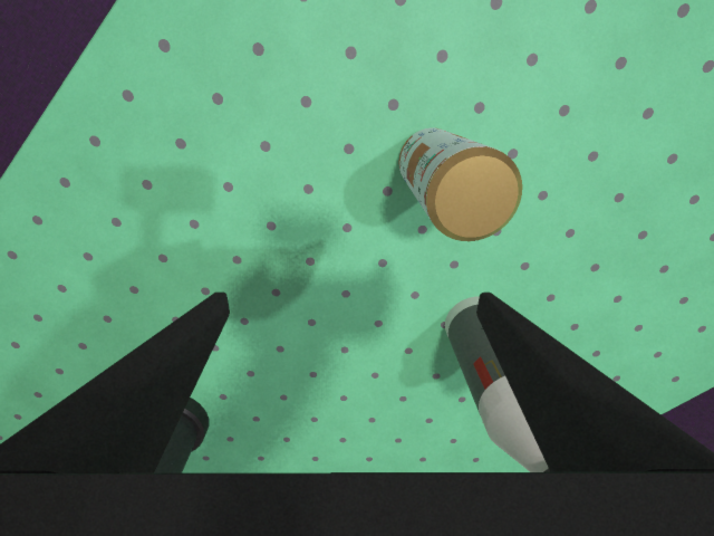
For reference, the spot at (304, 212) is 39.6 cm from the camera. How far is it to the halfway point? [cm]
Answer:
19.8 cm
